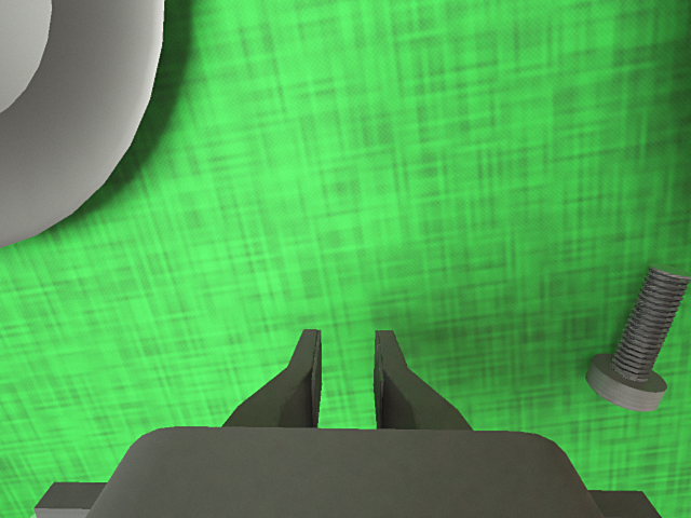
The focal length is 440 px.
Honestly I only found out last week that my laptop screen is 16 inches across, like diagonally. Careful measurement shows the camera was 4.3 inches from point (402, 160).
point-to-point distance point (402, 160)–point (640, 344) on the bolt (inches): 3
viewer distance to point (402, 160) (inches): 4.3
